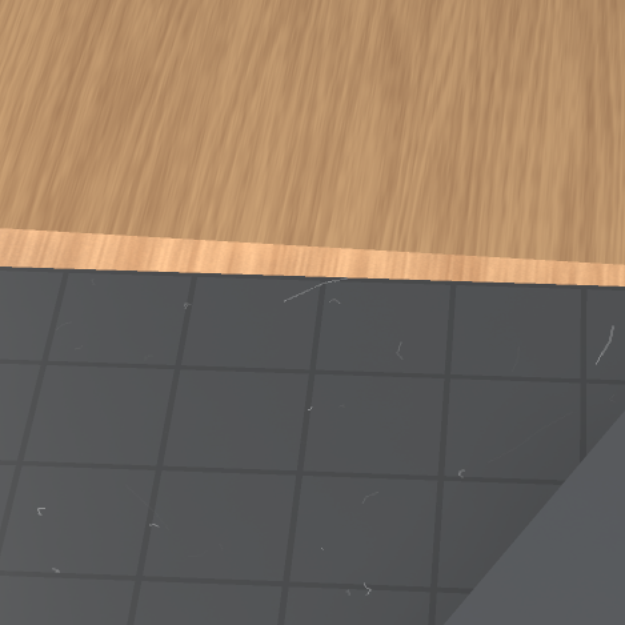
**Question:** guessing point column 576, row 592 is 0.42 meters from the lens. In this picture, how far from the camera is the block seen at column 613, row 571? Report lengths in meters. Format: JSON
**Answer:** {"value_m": 0.48}

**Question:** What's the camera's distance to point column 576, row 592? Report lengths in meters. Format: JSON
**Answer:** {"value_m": 0.477}

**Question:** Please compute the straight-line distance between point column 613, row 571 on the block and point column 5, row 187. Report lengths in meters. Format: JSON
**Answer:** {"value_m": 1.291}

